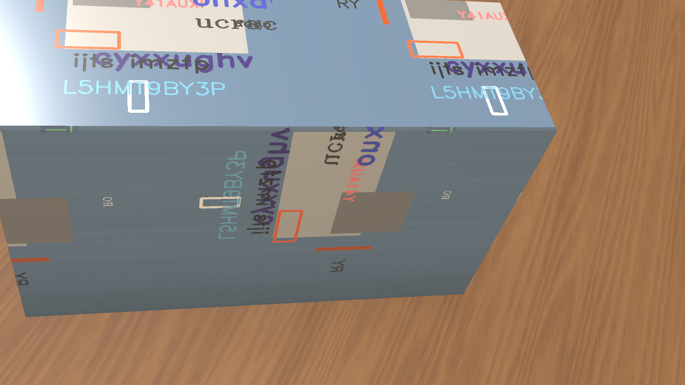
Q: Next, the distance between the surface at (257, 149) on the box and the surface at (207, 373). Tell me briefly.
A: Just about 92 mm.
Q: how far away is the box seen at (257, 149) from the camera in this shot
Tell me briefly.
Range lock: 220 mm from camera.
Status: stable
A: That's 220 mm.
